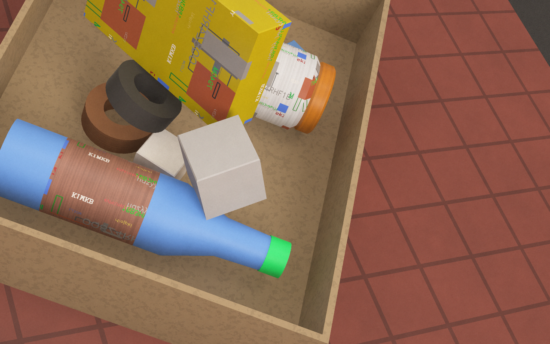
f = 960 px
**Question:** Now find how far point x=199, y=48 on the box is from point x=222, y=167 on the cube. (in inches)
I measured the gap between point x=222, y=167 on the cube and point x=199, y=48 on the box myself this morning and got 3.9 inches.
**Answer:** 3.9 inches

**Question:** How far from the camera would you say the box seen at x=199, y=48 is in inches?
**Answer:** 28.9 inches

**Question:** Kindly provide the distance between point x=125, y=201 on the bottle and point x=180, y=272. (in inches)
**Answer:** 3.2 inches

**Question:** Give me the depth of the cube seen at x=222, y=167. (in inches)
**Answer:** 27.5 inches

